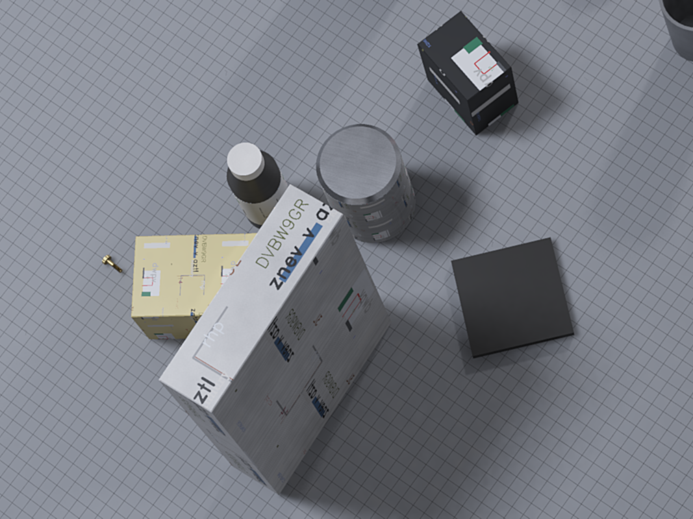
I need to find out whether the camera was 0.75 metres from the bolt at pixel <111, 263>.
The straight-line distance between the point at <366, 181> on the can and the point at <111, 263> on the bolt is 0.27 metres.
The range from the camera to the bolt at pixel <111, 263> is 2.05 metres.
